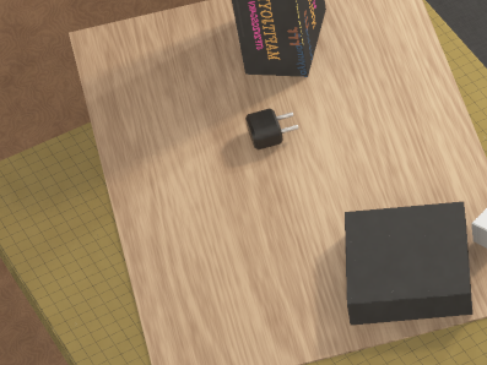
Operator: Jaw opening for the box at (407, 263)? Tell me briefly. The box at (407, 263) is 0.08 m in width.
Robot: In reality, the box at (407, 263) is 0.08 m wide.
